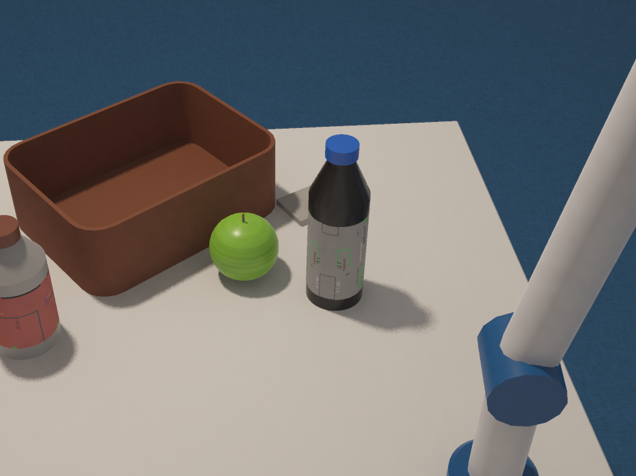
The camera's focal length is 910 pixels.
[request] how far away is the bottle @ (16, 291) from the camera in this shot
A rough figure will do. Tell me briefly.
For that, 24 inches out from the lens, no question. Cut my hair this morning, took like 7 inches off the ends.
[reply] 24 inches, going by the figure you gave.
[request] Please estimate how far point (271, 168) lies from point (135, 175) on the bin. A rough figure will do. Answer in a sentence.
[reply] I get 6 inches.
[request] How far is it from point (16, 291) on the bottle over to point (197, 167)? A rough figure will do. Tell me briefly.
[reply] 10 inches
